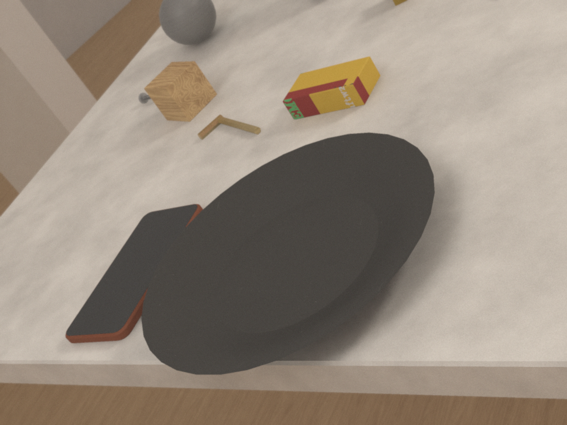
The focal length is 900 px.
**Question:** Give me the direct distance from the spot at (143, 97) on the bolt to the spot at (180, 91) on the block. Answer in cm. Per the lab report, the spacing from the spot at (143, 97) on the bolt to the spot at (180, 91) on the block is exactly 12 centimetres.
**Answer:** 12 centimetres

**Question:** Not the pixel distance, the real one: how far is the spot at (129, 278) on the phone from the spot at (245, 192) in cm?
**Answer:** I get 11.2 centimetres.

